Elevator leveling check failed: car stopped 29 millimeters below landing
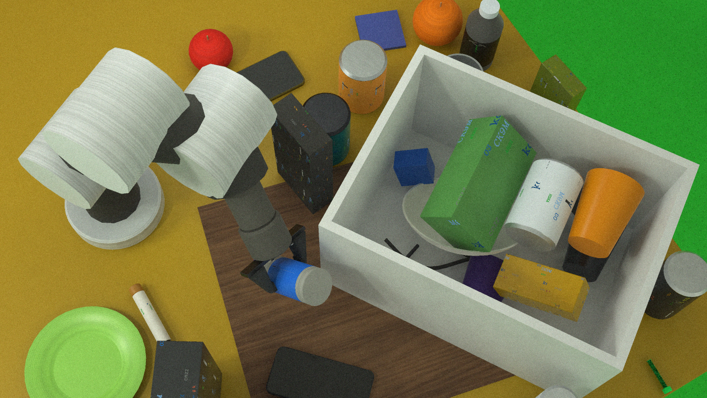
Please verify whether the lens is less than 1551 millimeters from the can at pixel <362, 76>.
Yep.
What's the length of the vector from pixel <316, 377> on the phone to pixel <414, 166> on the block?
336 millimeters.
